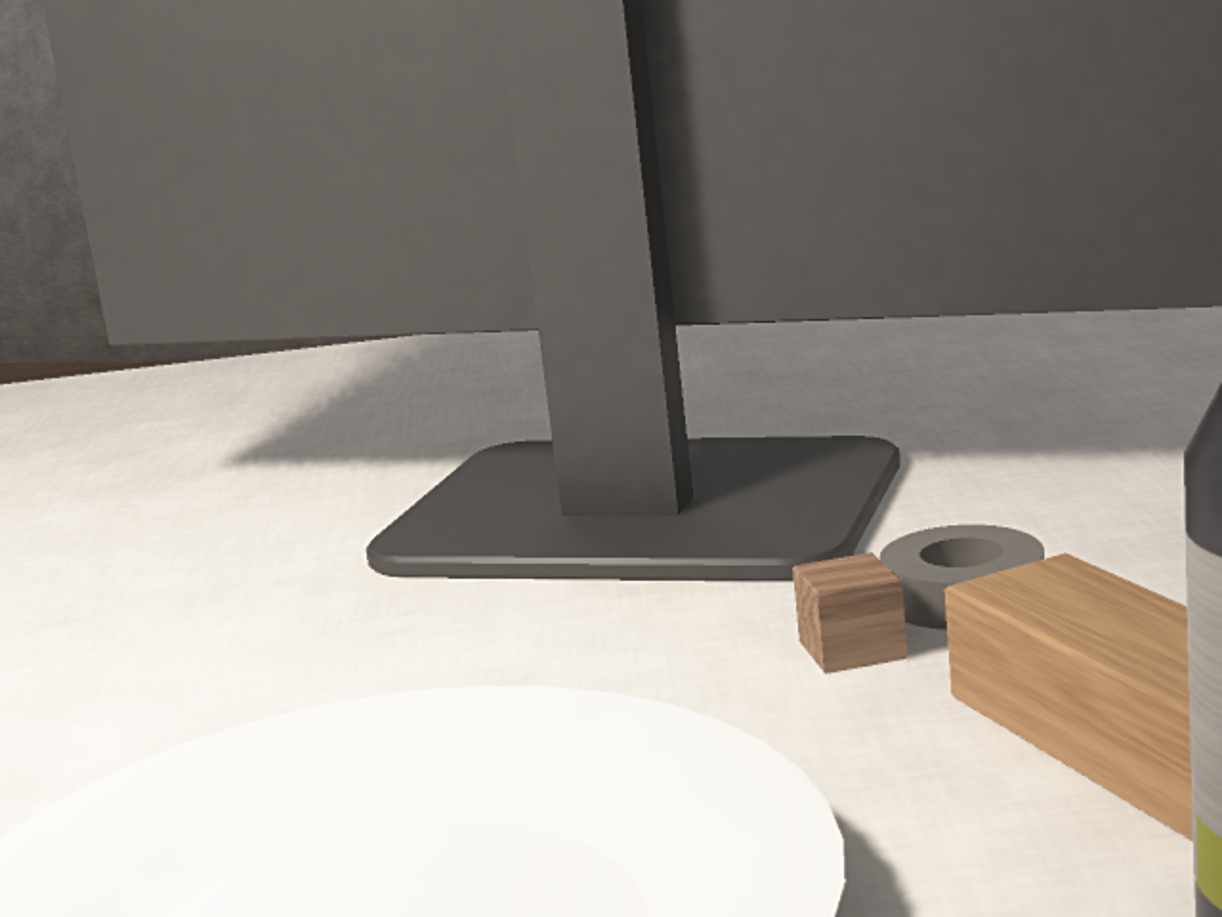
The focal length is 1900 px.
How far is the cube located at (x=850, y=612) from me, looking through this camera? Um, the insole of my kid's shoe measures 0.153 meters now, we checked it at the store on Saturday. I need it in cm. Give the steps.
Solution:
Physical size: about 3.9 cm
Opposite edges: (798, 621), (902, 604)
Size in pixels = sqrt((902 - 798)^2 + (621 - 604)^2) = 105 px
Distance = focal length * physical size / size in pixels = 1900 * 3.9 / 105 = 70.6 cm
